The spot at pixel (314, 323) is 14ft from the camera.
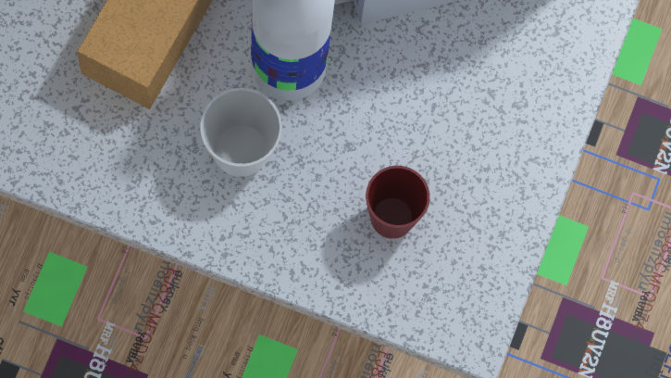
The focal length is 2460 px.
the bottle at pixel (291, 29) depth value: 10ft
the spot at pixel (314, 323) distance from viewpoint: 14ft
